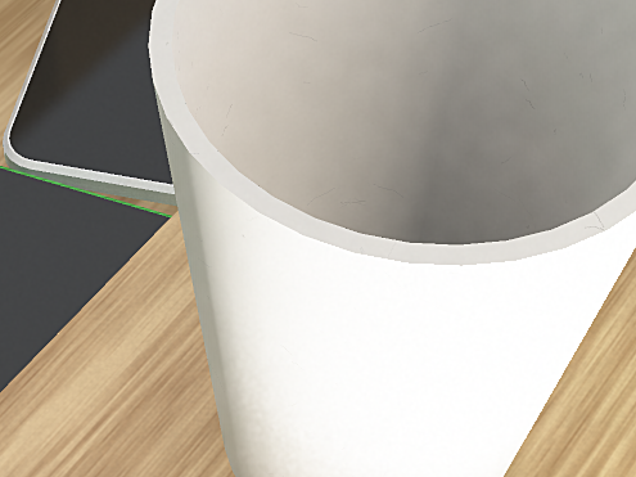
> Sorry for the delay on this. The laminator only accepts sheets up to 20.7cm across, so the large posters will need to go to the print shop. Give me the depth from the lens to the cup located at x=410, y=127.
26.7cm
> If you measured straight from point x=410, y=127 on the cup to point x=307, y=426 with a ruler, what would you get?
5.7cm
